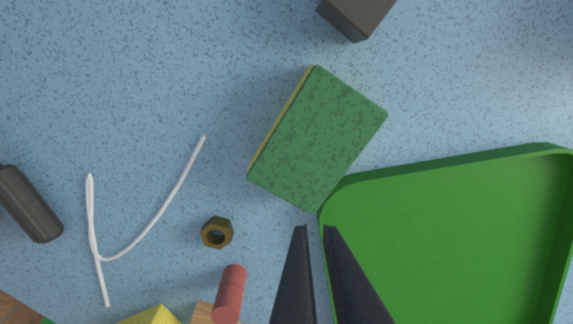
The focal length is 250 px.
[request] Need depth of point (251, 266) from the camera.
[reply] The camera is separated from point (251, 266) by 255 millimetres.
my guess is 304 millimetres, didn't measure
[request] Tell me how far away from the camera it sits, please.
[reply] The camera sees point (251, 266) at a depth of 255 millimetres.
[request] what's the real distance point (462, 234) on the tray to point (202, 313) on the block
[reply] As the crow flies, point (462, 234) on the tray to point (202, 313) on the block is 271 millimetres.
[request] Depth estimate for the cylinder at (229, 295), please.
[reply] The camera sees the cylinder at (229, 295) at a depth of 218 millimetres.
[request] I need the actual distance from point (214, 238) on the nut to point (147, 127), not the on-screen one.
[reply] The Euclidean distance from point (214, 238) on the nut to point (147, 127) measures 113 millimetres.
